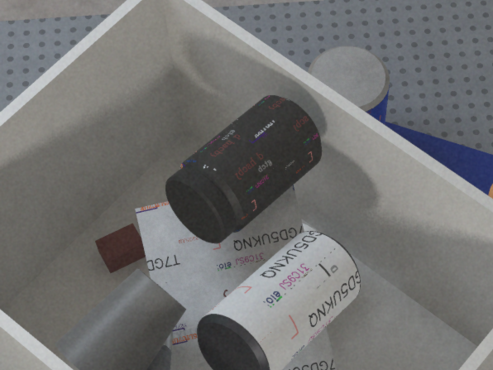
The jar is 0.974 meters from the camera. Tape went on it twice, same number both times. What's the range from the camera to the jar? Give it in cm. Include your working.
Distance from the camera ≈ 97.4 cm (as stated)
Answer: 97.4 cm
